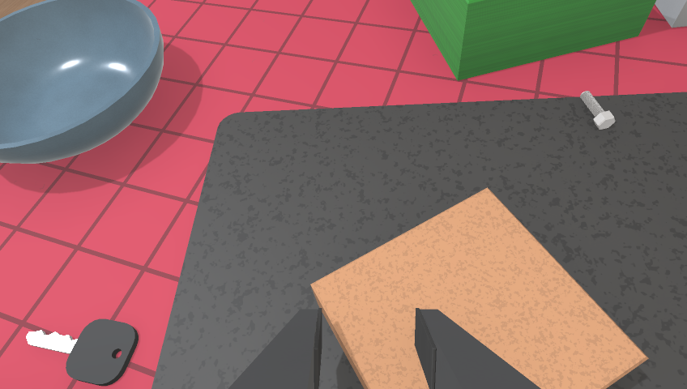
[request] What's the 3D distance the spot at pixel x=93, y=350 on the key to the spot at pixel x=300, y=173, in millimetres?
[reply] 117 millimeters
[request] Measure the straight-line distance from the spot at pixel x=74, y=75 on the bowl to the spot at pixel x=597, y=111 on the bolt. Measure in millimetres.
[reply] 302 millimeters
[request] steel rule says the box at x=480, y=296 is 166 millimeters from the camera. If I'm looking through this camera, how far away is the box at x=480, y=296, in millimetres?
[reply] 166 millimeters
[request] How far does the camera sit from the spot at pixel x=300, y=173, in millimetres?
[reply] 235 millimeters
